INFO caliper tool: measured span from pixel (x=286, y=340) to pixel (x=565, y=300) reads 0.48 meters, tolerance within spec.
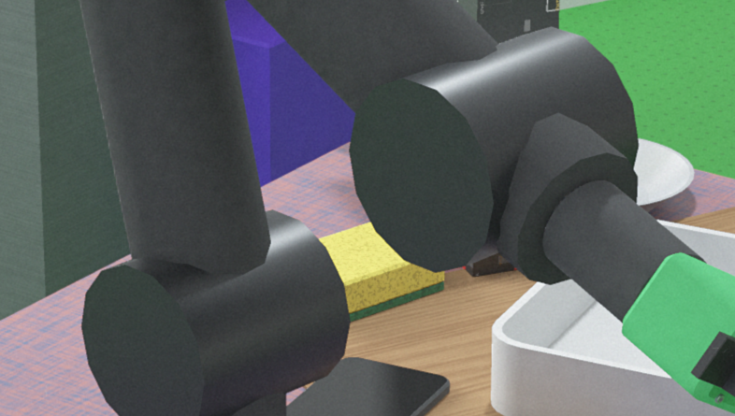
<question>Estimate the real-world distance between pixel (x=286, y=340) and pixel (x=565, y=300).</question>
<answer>0.48 meters.</answer>
